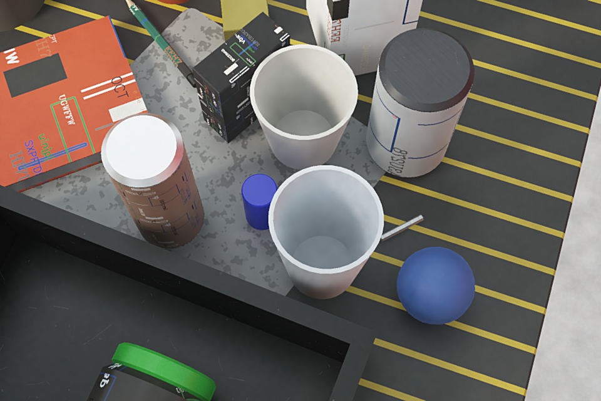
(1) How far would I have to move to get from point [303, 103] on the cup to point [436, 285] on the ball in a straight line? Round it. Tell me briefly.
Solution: 19cm or so.
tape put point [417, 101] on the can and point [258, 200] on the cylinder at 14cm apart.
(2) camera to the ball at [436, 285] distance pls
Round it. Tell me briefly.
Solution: The depth is 59cm.
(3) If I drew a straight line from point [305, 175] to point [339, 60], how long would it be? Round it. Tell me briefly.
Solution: It comes to 11cm.
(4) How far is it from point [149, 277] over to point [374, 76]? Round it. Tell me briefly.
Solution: It comes to 26cm.
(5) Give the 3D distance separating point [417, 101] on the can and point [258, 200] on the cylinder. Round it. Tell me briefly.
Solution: It comes to 14cm.
